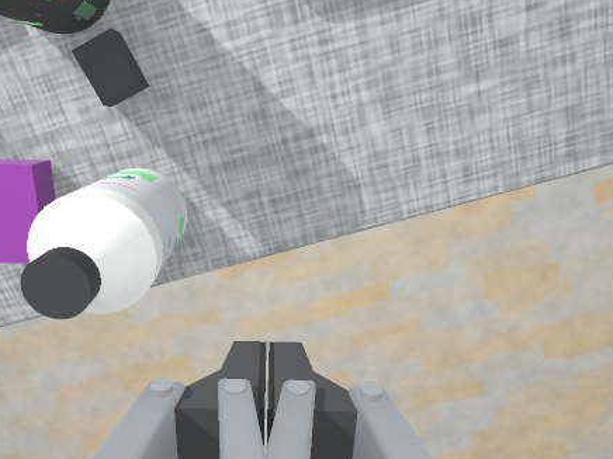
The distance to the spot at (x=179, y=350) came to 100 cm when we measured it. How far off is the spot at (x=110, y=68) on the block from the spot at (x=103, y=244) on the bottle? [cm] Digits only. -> 12.7
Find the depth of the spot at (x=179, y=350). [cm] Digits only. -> 100
